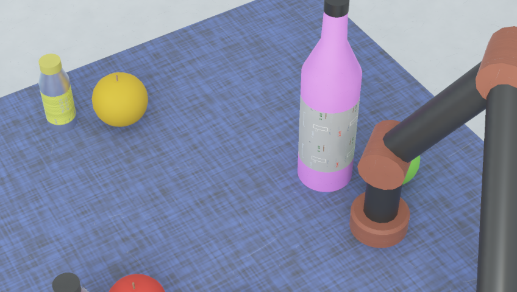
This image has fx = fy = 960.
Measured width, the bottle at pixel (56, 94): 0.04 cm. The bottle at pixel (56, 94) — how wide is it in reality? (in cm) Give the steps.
0.04 cm can't be right, so I'll go by the picture.
Distance: about 134.3 cm
Endpoints: (41, 95), (71, 89)
Size in the image = sqrt((71 - 41)^2 + (95 - 89)^2) = 31 px
Actual size = distance * size in the image / focal length = 134.3 * 31 / 960 = 4.3 cm
